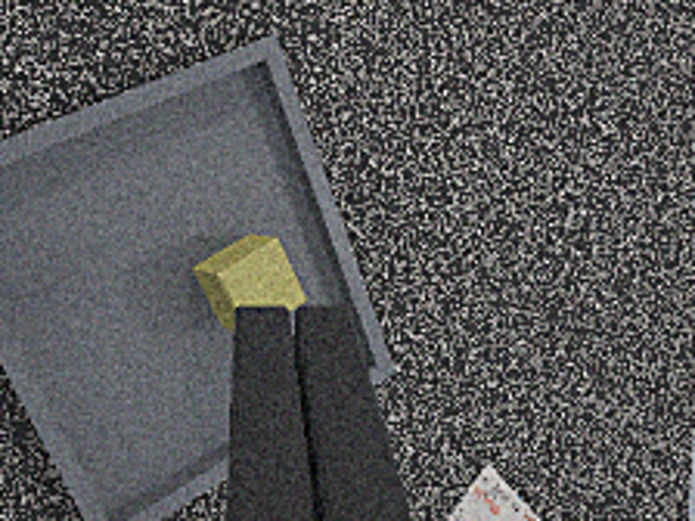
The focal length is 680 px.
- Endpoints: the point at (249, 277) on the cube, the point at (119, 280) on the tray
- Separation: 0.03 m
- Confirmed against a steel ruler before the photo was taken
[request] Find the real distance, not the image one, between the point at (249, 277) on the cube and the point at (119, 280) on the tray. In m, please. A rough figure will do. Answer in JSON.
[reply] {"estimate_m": 0.03}
